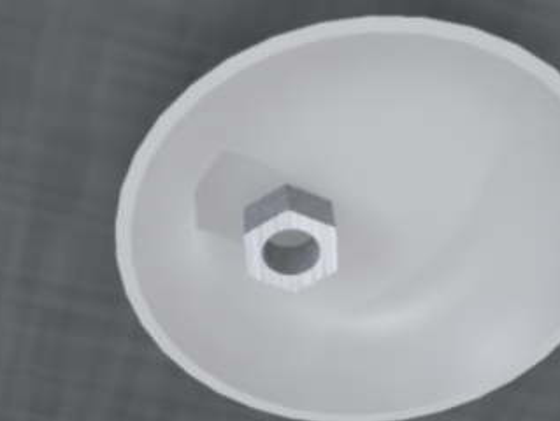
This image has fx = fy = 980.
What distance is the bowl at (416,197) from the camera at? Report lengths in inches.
8.4 inches
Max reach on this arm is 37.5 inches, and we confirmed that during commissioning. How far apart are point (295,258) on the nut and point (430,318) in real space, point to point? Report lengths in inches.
1.5 inches
